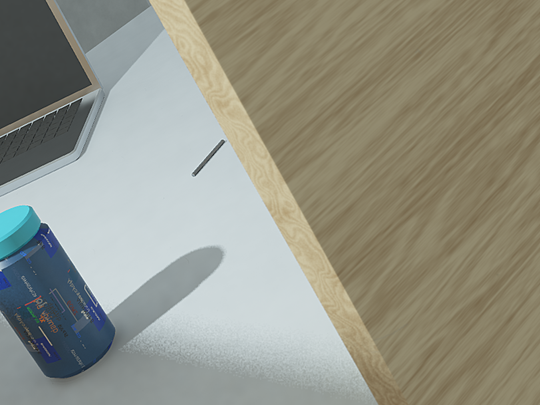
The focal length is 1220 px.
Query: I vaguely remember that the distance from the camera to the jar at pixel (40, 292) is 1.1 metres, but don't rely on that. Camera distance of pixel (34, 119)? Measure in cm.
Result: 159.7
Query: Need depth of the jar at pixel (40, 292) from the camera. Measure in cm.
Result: 89.4
